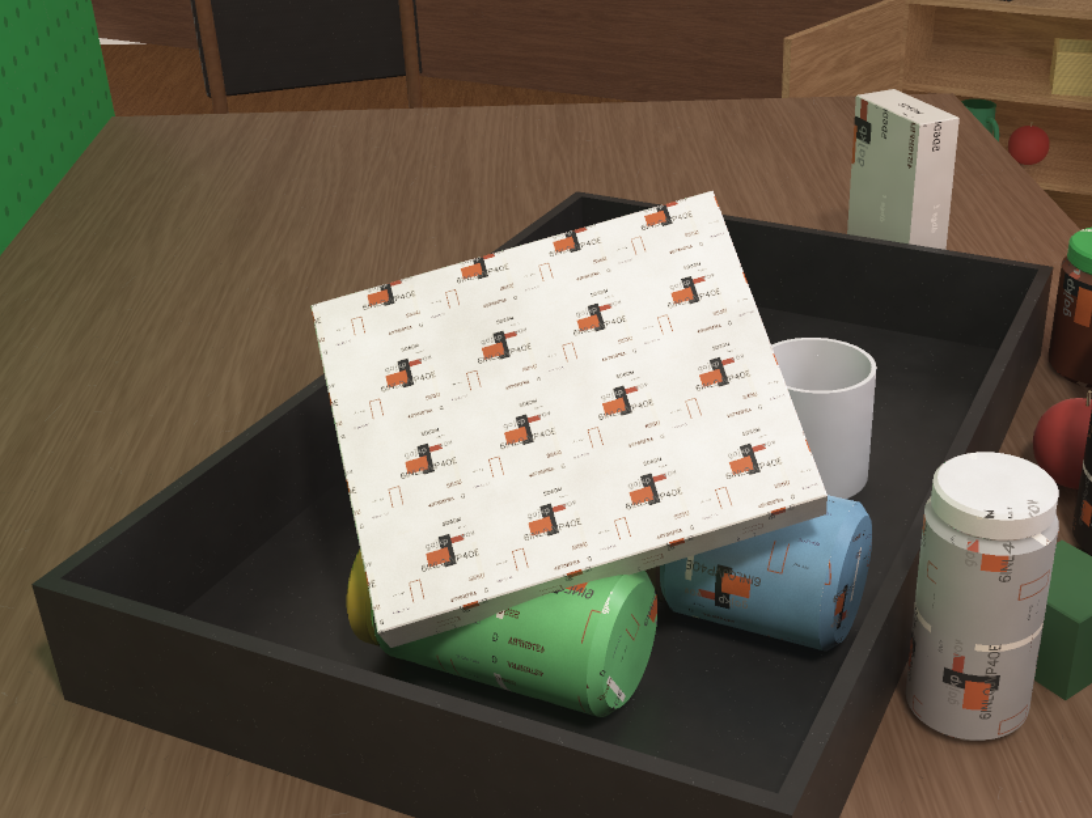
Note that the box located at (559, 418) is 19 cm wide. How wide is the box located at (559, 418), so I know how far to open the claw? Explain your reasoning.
Actual span: about 19.0 cm (given)
So the width is 19.0 cm.
